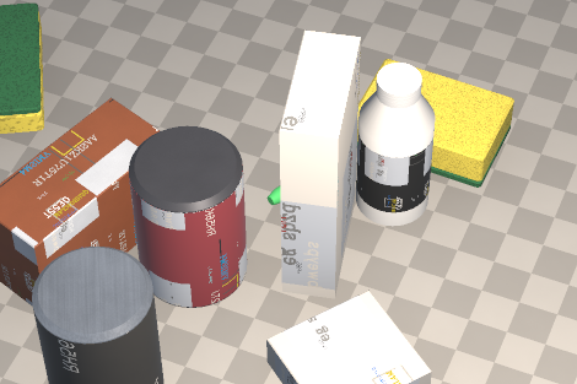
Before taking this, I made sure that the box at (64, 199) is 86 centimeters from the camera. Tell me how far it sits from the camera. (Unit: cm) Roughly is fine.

86 centimeters

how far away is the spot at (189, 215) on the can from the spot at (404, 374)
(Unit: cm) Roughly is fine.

about 13 centimeters

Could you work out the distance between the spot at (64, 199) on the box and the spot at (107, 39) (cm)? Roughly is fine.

about 18 centimeters

